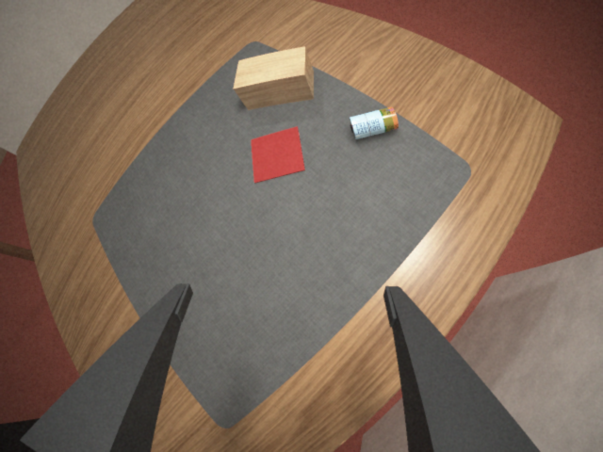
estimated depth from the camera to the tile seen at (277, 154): 13 inches
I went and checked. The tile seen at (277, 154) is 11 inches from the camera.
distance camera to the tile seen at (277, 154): 11 inches
